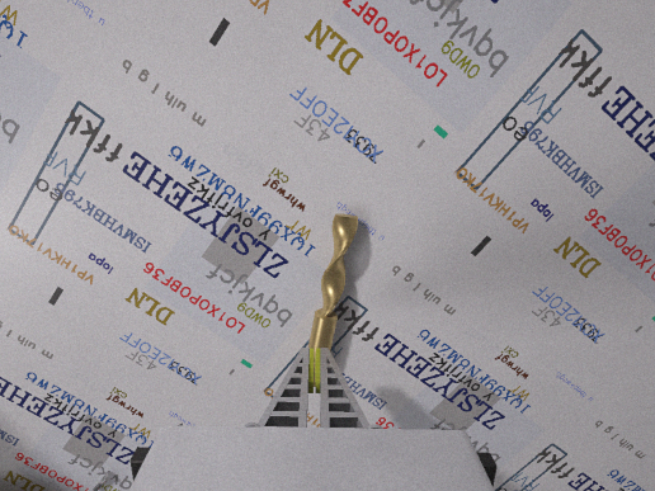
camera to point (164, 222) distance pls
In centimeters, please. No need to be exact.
About 20 cm from the camera.
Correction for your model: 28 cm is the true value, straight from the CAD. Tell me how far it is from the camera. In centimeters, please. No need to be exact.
No need to estimate: it's 28 cm.
